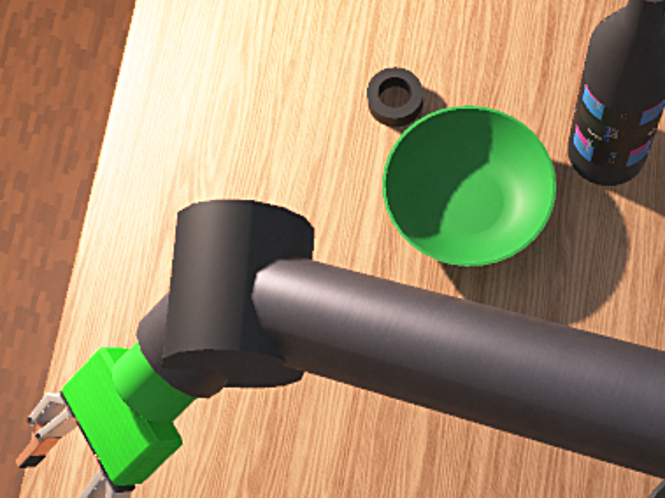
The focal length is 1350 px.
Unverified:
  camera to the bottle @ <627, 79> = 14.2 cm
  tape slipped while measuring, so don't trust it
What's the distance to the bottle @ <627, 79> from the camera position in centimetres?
107.5 cm
